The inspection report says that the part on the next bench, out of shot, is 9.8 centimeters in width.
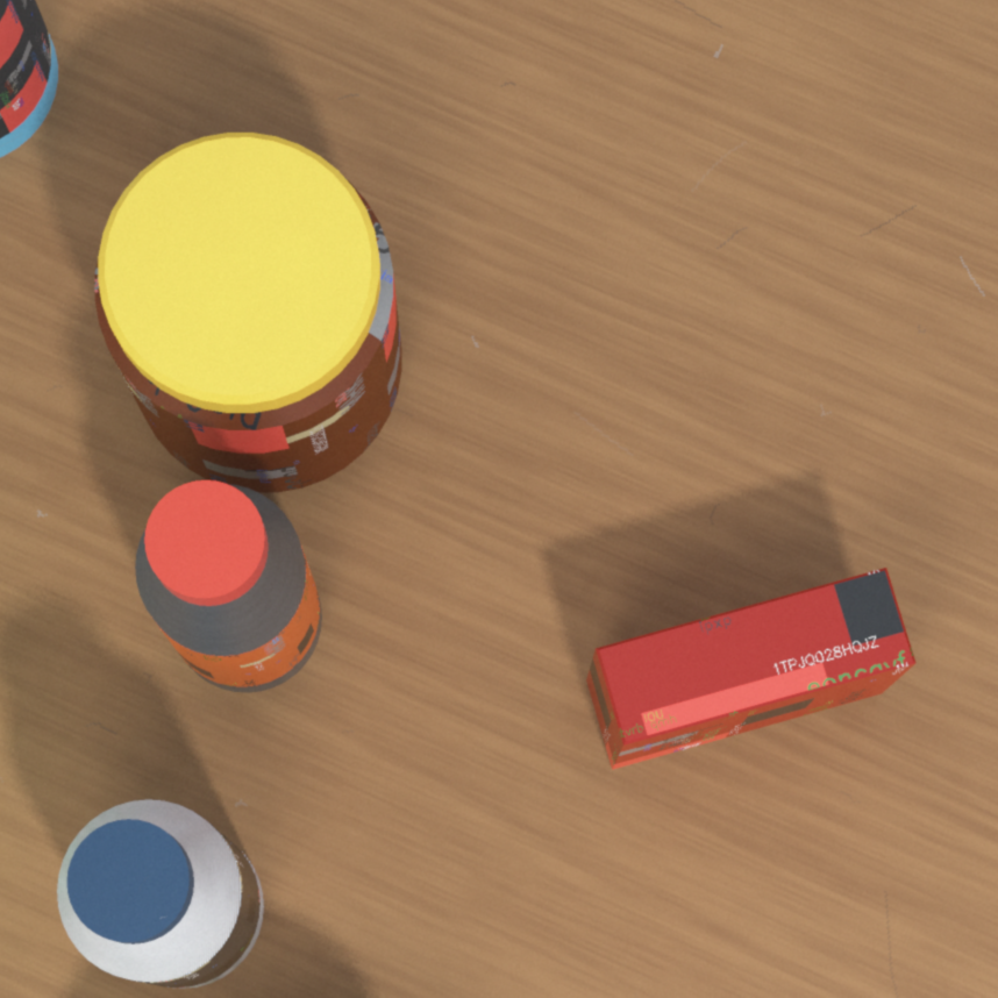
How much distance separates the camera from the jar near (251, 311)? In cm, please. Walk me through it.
Real size: about 7.9 cm
Edges: (124, 379), (385, 242)
Apparent size = sqrt((385 - 124)^2 + (379 - 242)^2) = 295 px
Focal length: about 2940 px
Distance = focal length * real size / apparent size = 2940 * 7.9 / 295 = 78.7 cm
